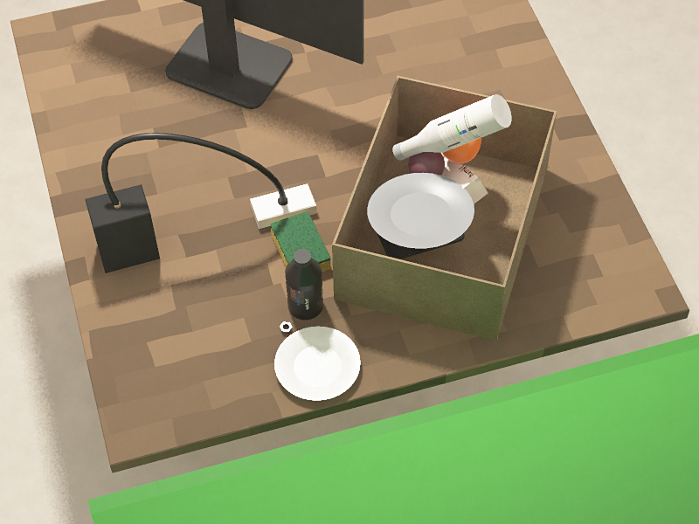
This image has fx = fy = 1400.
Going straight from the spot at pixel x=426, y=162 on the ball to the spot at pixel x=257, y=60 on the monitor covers 0.5 metres.
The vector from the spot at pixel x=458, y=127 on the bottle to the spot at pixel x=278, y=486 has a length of 0.86 metres.
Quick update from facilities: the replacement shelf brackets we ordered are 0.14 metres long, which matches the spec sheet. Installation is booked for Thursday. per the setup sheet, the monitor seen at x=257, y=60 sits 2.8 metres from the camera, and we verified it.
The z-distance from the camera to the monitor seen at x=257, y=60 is 2.8 metres.
